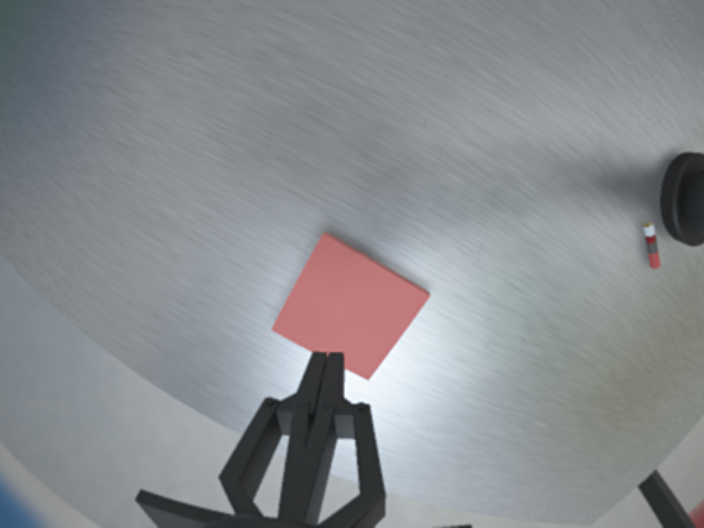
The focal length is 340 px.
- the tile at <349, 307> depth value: 25.7 cm
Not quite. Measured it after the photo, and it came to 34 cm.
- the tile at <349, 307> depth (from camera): 34 cm
